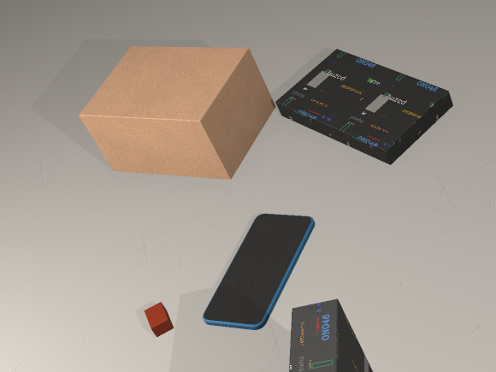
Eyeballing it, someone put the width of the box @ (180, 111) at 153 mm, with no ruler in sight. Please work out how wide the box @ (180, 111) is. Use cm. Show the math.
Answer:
Depth ≈ 136.0 cm
Endpoints: (175, 174), (179, 47)
Size in pixels = √((179 − 175)² + (174 − 47)²) = 127 px
Focal length ≈ 1120 px
True size = depth × size in pixels / focal length = 136.0 × 127 / 1120 = 15.4 cm
